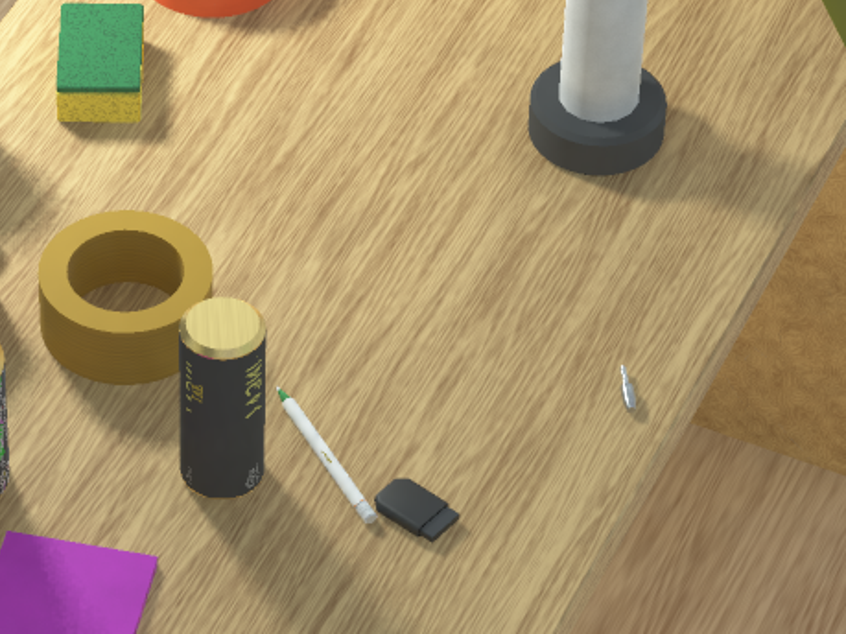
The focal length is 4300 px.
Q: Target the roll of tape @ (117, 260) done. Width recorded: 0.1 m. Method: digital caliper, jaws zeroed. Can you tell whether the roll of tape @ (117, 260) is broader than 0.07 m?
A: Yes.
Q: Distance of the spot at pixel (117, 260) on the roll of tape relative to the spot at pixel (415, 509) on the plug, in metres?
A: 0.25
